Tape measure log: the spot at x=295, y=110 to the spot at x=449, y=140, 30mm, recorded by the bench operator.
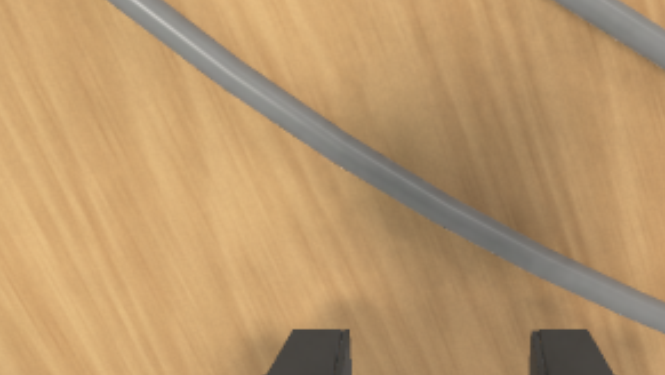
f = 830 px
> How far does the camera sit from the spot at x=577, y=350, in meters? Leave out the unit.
0.122
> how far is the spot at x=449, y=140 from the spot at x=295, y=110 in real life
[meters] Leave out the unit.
0.03
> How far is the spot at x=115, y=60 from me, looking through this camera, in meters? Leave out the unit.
0.16
